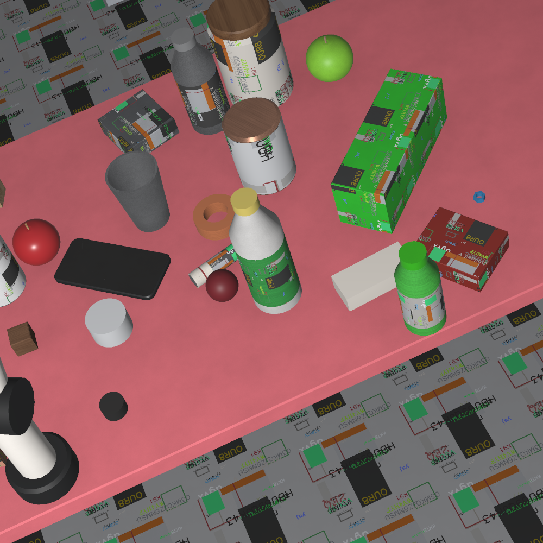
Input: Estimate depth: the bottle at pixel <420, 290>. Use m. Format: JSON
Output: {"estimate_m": 1.36}
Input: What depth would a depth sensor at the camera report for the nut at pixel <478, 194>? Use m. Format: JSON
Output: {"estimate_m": 1.52}
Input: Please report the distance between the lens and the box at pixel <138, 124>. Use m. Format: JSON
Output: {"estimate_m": 1.68}
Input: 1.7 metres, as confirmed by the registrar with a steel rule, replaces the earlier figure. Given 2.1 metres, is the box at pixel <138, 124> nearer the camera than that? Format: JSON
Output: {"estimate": true}
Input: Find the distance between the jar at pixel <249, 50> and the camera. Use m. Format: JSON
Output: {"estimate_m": 1.6}
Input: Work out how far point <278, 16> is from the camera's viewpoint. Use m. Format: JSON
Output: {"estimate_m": 2.89}
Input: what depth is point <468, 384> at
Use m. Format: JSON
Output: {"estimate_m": 2.23}
